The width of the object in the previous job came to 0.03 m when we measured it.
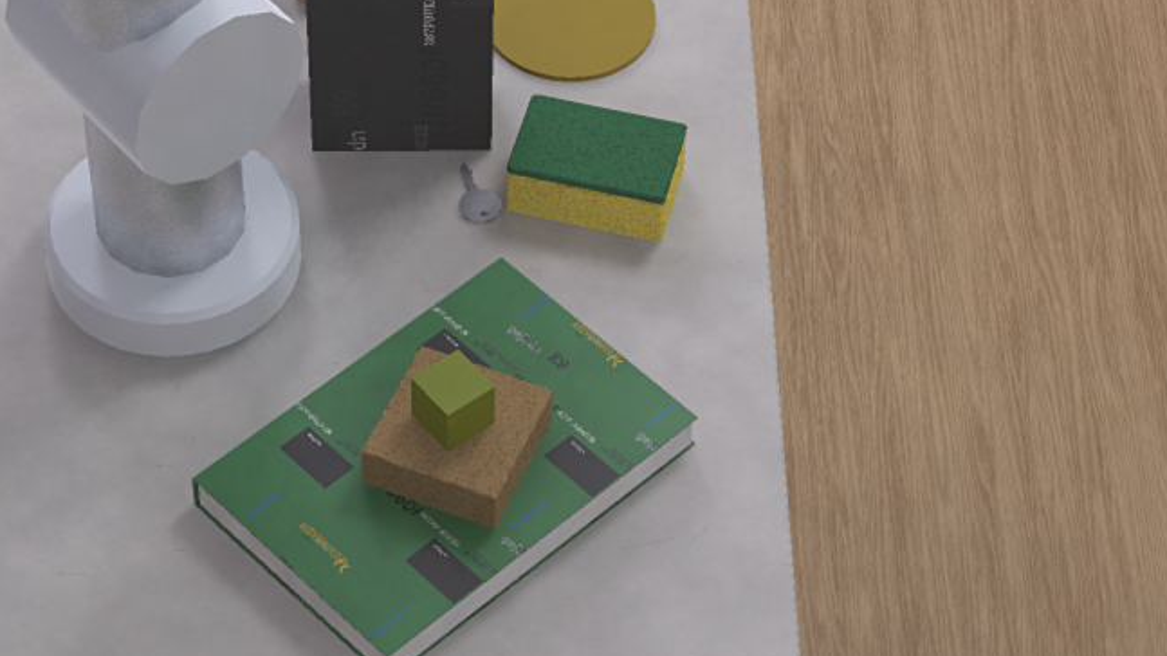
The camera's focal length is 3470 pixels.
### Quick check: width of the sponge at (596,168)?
Approx. 0.09 m

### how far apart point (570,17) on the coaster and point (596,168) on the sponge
Approx. 0.15 m

